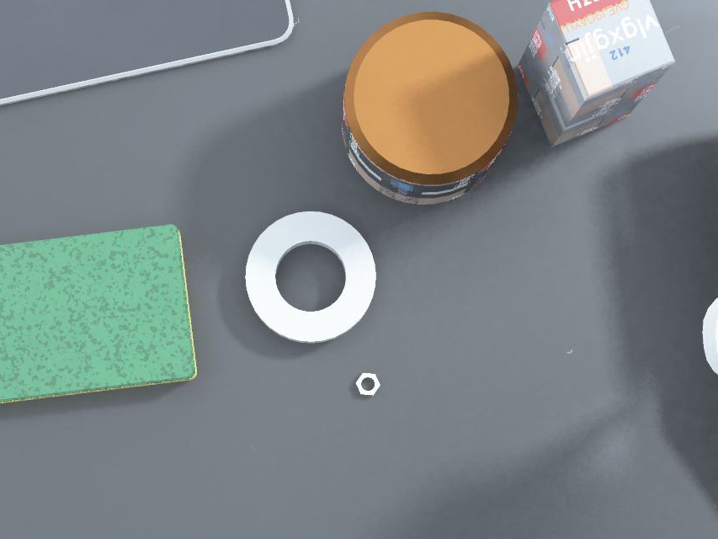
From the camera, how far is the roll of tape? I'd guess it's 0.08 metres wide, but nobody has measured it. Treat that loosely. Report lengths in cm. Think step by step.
Physical span ≈ 5.9 cm
Edge pixels: (264, 323), (357, 230)
Span in the image = √((357 - 264)² + (323 - 230)²) = 132 px
Focal length ≈ 3170 px
Distance = focal length × physical span / span in the image = 3170 × 5.9 / 132 = 141.7 cm
